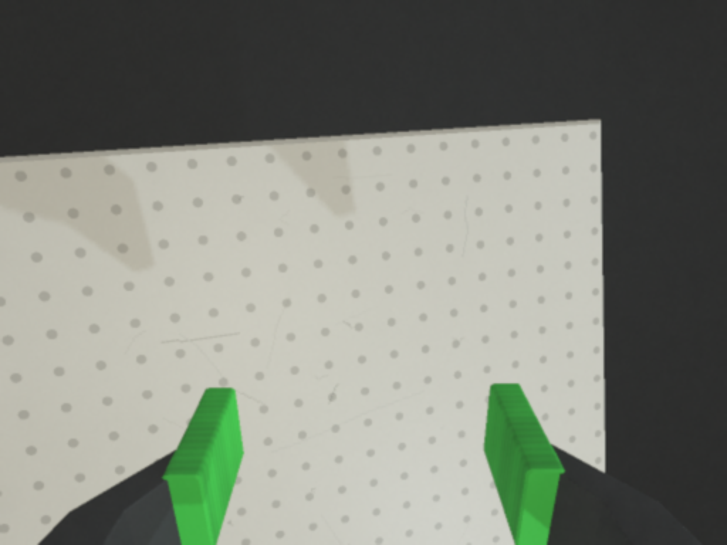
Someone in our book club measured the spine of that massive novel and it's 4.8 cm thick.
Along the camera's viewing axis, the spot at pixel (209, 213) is 17.4 cm out.
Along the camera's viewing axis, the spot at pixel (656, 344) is 139.8 cm out.
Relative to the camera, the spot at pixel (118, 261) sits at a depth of 16.9 cm.
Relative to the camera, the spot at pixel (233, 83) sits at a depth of 105.1 cm.
